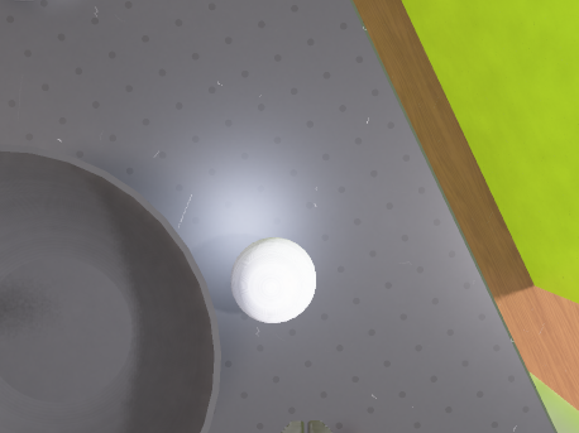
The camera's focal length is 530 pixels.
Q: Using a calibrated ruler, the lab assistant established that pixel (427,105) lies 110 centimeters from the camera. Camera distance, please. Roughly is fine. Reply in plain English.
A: The z-distance from the camera to pixel (427,105) is 110 centimeters.
